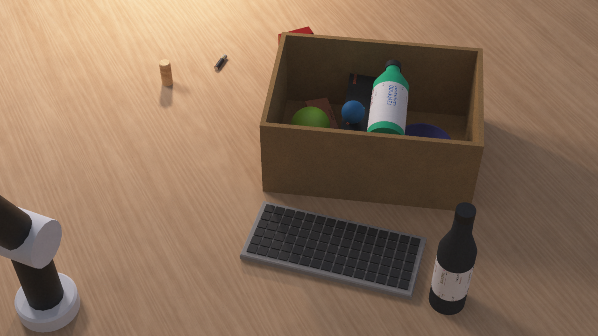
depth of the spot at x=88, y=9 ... 1.99 metres
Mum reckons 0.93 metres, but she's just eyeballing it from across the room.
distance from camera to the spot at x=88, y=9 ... 1.99 metres
